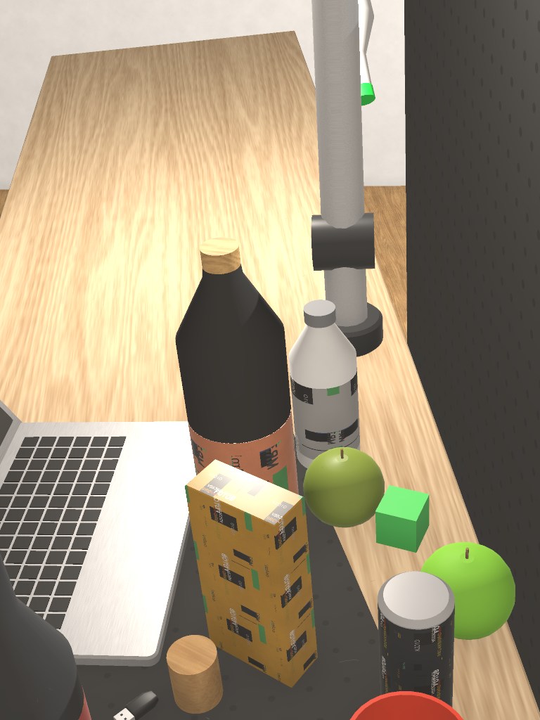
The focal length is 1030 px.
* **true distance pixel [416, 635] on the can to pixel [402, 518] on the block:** 9 inches
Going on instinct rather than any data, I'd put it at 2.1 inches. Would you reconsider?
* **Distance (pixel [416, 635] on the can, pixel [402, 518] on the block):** 9 inches
